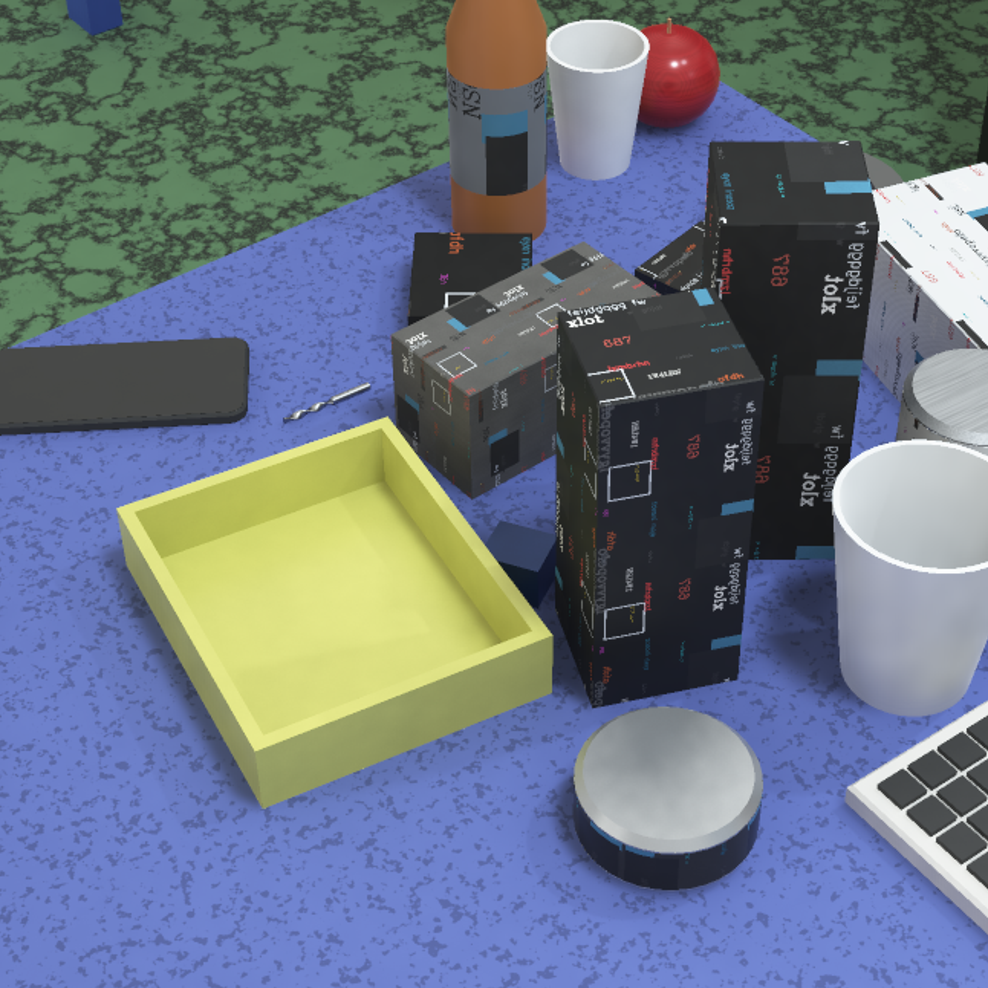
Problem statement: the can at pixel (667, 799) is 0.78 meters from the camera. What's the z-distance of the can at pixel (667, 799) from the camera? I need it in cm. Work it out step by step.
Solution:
Distance from the camera = 78.0 cm (given)
No estimate is needed, so the answer is 78.0 cm.
